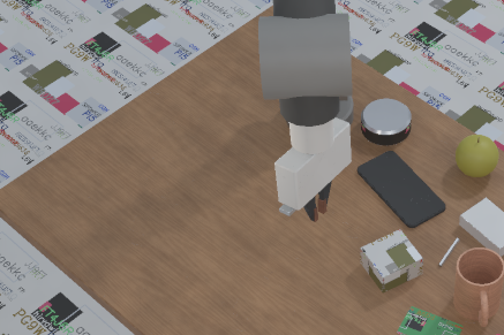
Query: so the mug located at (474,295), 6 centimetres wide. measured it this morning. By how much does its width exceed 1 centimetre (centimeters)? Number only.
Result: 5
